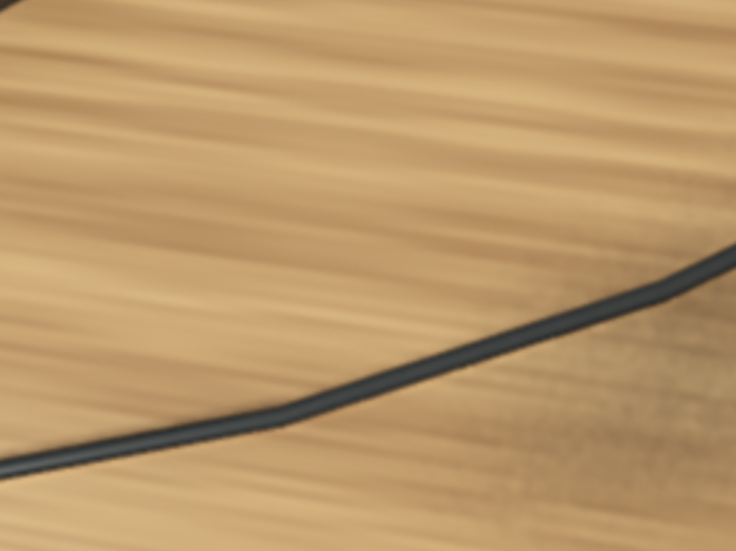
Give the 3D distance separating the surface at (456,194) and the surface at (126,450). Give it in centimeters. 6.8 centimeters
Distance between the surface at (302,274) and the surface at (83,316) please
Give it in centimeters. 3.7 centimeters
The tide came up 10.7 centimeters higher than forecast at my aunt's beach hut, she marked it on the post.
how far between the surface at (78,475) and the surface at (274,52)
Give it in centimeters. 7.8 centimeters
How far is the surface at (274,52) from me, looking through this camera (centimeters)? 26.8 centimeters
